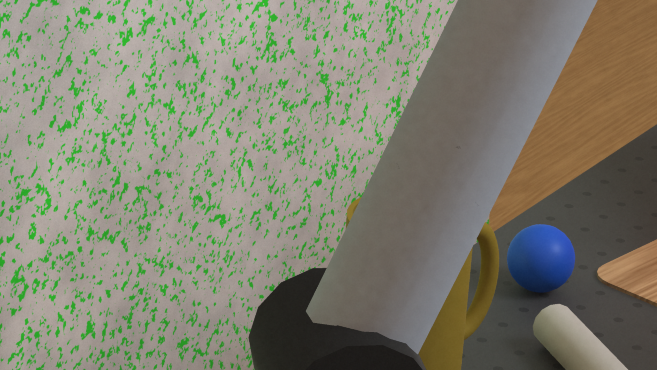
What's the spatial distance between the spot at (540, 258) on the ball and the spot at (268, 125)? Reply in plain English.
In the real scene, the spot at (540, 258) on the ball and the spot at (268, 125) are separated by 10.8 inches, point to point.
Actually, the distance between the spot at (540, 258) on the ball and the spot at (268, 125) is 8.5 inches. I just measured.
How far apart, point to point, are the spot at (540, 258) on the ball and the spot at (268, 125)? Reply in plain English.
The straight-line distance between the spot at (540, 258) on the ball and the spot at (268, 125) is 8.5 inches.
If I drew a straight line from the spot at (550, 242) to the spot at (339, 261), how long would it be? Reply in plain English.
From the spot at (550, 242) to the spot at (339, 261) it is 14 inches.
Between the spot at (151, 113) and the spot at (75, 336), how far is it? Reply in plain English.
In the real scene, the spot at (75, 336) and the spot at (151, 113) are separated by 4.4 inches, point to point.
